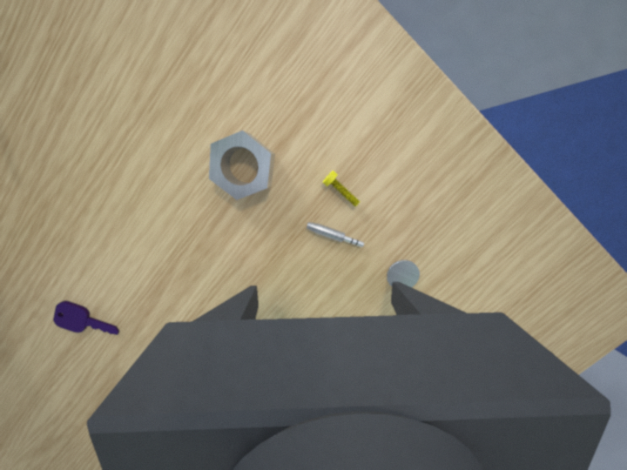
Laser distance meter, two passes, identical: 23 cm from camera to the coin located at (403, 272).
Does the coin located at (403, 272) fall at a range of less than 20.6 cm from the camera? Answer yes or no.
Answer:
no
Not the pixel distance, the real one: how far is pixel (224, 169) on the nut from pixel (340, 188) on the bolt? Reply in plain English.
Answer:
8.7 cm
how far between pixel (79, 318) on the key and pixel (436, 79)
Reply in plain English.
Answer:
It comes to 35.5 cm.
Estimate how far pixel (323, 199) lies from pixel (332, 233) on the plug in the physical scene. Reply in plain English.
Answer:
Straight line: 2.8 cm.
